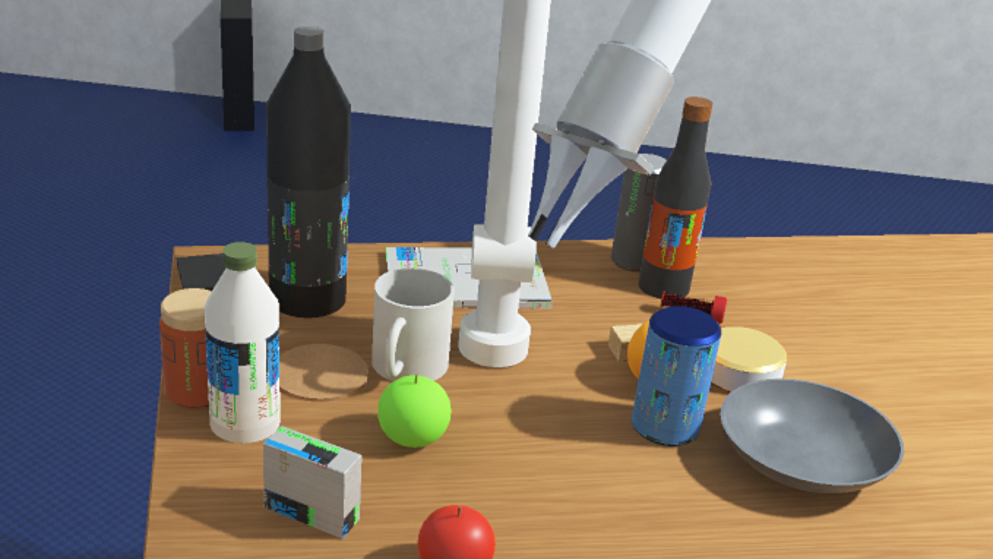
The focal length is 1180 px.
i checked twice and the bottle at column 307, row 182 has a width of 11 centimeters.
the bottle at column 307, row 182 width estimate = 11 centimeters
